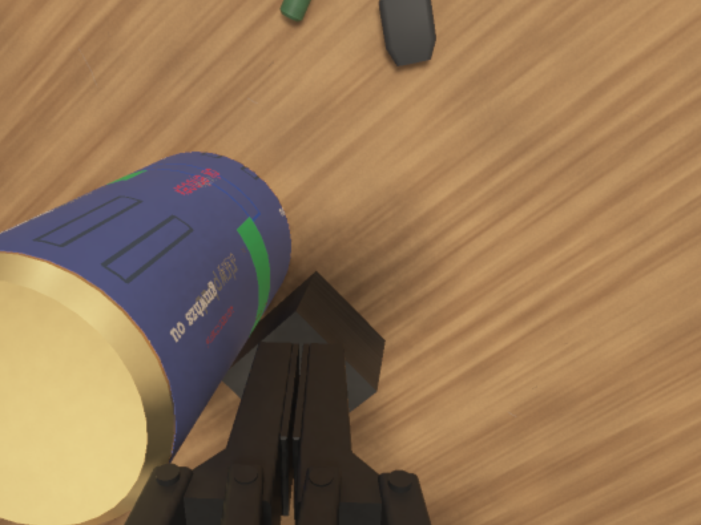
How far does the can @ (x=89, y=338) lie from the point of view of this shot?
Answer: approx. 120 mm
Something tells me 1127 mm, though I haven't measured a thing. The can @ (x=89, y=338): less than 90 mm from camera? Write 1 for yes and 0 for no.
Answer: 0
